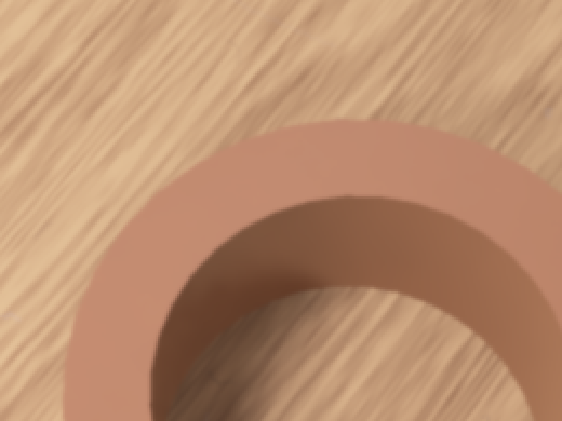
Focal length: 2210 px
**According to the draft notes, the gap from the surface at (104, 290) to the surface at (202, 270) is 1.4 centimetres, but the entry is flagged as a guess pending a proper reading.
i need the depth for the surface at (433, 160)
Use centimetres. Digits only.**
41.1

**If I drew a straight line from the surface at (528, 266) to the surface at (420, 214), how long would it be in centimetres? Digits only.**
2.3

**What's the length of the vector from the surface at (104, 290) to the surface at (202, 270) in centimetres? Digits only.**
1.9

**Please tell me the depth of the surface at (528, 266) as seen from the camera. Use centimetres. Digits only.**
40.3

